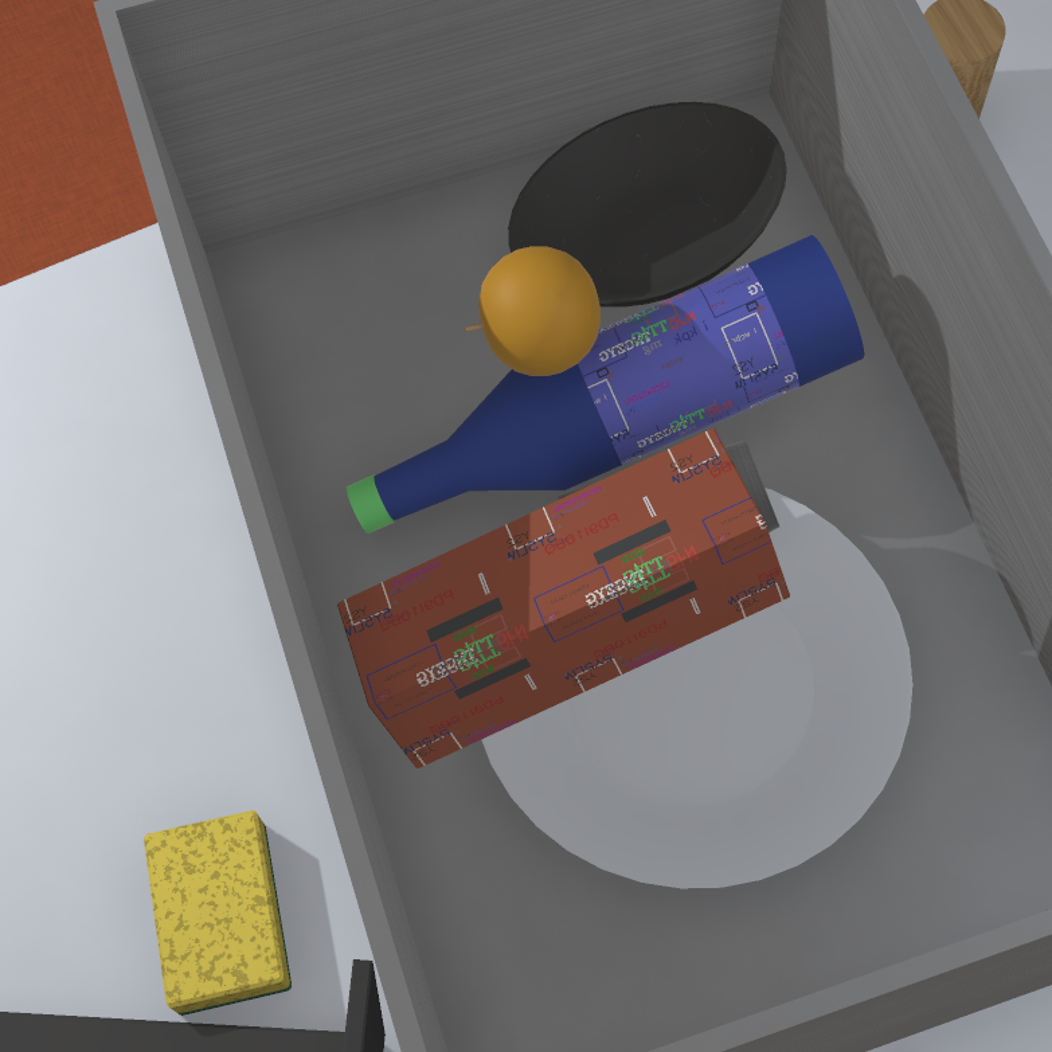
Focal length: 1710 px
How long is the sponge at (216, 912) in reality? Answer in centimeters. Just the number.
9.7
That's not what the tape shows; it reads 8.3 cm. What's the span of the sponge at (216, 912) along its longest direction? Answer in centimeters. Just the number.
8.3
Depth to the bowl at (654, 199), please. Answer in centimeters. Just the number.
90.9
